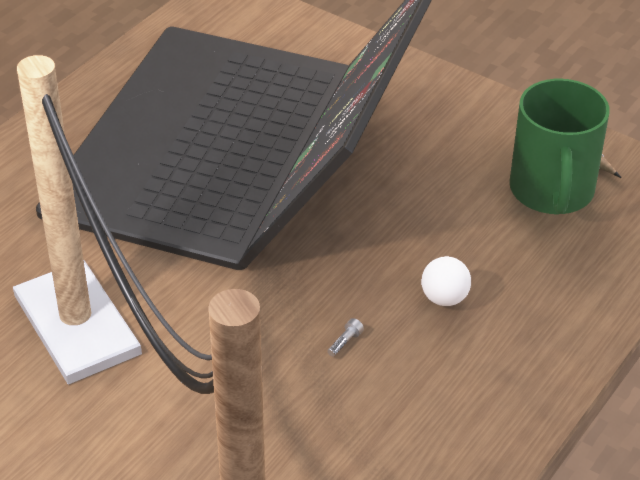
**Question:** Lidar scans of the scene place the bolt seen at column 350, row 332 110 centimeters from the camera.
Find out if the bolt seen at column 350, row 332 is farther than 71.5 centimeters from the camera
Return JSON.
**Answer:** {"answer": true}

